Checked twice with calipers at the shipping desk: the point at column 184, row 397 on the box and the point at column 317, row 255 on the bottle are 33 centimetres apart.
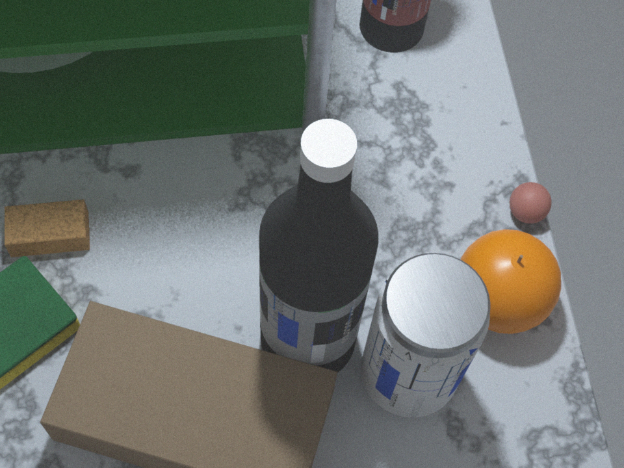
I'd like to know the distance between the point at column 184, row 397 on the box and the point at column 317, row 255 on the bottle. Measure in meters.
0.33 m.
